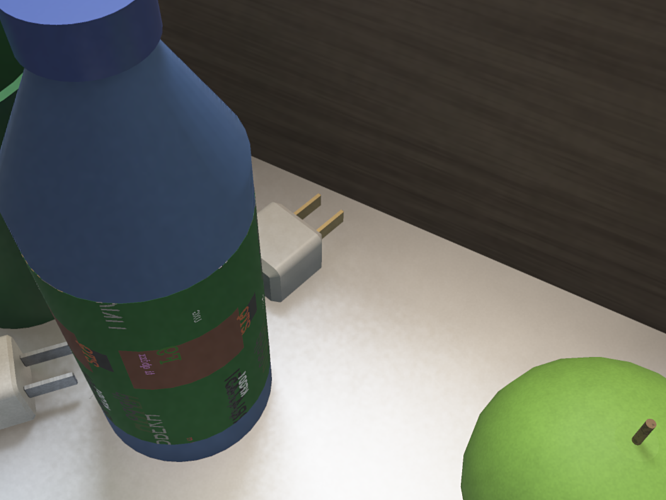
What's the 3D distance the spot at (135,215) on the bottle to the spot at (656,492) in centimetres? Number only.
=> 13.9
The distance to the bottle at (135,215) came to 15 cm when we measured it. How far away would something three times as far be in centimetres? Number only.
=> 45
